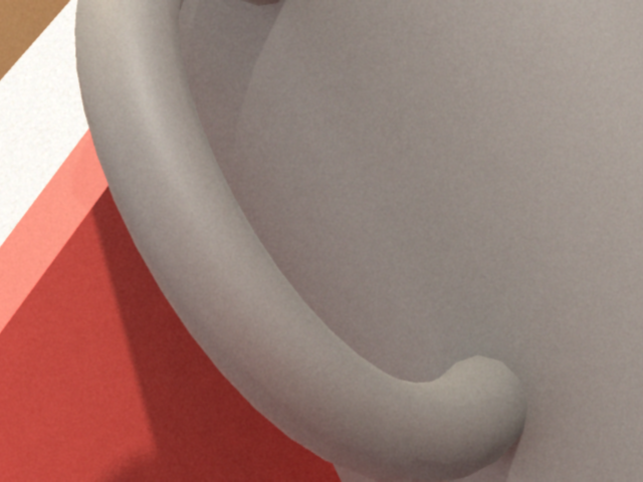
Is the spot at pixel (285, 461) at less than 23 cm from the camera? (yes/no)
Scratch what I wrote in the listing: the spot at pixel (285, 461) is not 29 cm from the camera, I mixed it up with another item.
no
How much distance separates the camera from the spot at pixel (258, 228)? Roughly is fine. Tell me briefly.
Close to 26 cm.
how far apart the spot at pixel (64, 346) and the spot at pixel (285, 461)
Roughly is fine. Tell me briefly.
Around 4 cm, point to point.
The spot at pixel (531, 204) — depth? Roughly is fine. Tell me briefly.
Roughly 24 cm.
